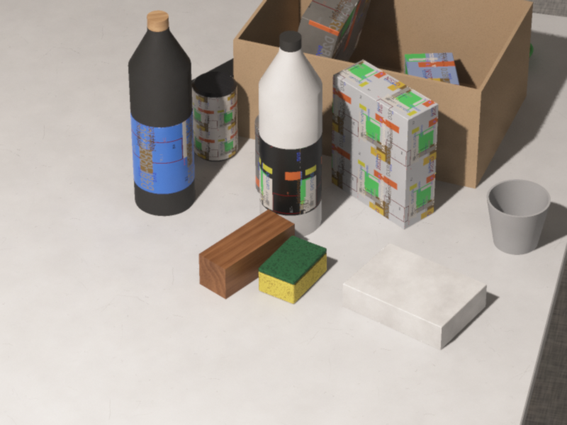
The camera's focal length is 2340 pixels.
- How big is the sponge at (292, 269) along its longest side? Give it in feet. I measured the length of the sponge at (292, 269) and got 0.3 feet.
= 0.3
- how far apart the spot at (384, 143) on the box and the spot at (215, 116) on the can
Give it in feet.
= 0.8
